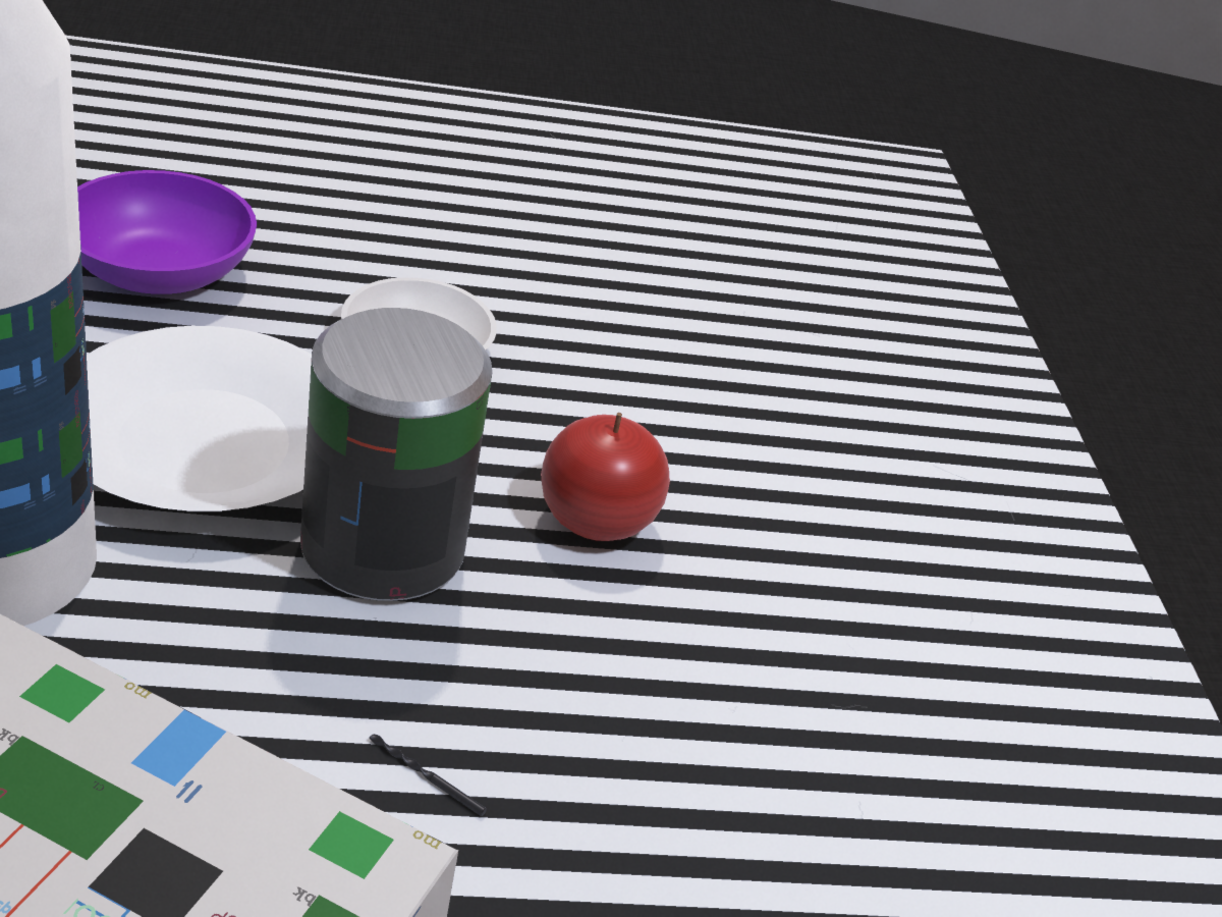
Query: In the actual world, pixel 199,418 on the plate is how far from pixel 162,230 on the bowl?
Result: Around 6.6 inches.
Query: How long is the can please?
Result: Around 5 inches.
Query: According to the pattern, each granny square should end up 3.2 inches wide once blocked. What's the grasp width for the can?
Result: Around 2.8 inches.
